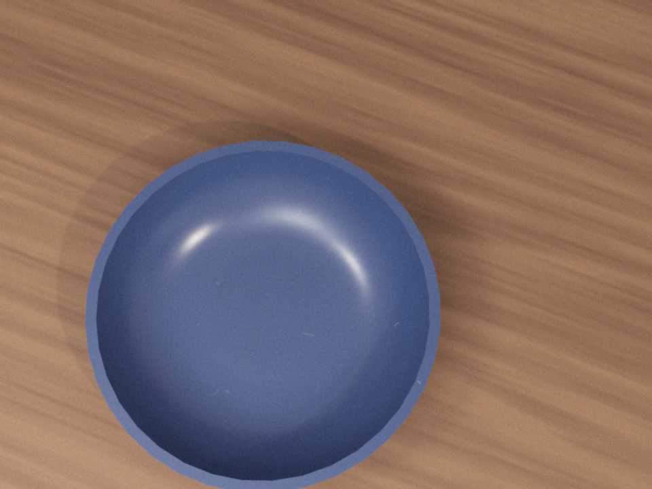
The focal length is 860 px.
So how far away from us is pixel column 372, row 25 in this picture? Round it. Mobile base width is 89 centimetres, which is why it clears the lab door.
Maybe 28 centimetres.
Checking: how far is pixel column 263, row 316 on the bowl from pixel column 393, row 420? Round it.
approx 5 centimetres
